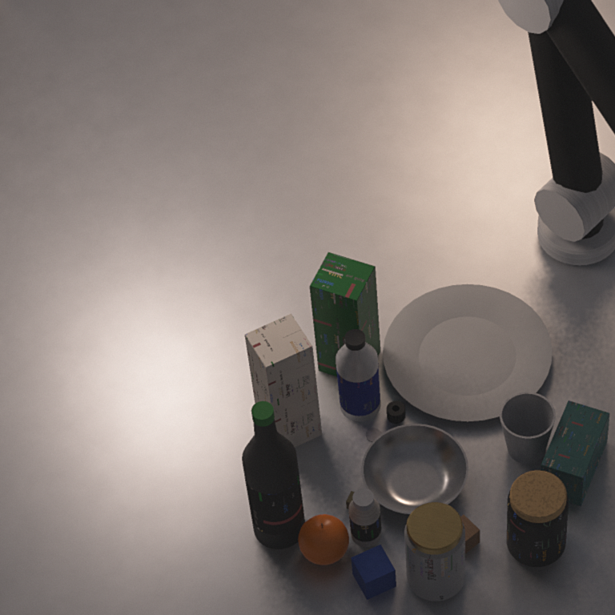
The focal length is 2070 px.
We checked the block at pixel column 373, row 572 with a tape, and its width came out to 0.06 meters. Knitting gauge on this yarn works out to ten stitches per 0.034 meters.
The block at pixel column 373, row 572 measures 0.06 meters across.
